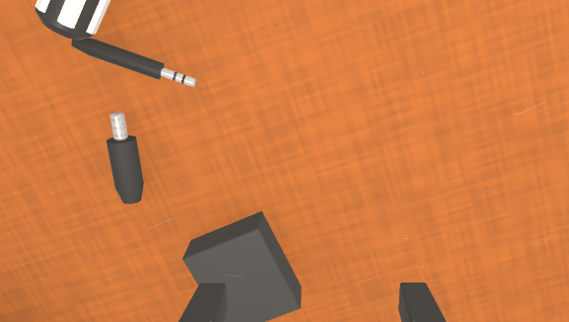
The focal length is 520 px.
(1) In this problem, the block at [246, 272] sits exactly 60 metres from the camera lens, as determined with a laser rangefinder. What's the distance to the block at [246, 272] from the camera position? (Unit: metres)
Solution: I think there's been a mix-up: it looks like 0.222 metres, not 60 metres.
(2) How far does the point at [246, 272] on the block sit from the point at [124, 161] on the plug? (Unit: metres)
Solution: Straight line: 0.068 metres.
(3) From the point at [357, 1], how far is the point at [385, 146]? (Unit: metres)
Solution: I'd say 0.06 metres.
